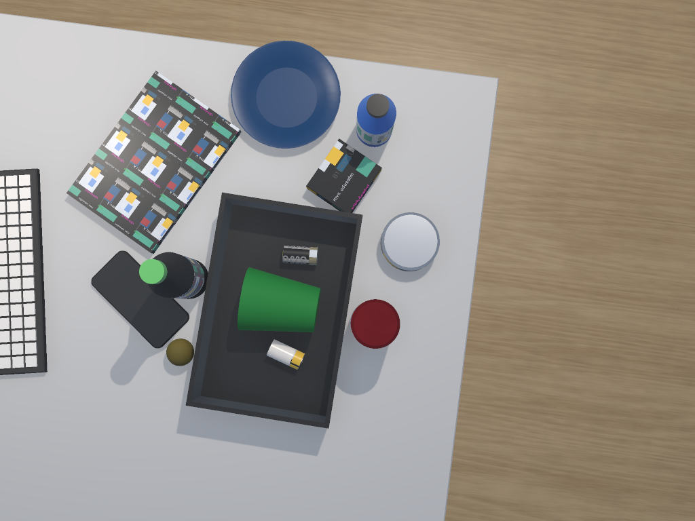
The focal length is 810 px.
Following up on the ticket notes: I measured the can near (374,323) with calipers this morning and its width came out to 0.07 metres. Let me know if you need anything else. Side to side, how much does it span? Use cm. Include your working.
Real size = 7.0 cm (your figure)
There's nothing to calculate: the width is 7.0 cm.
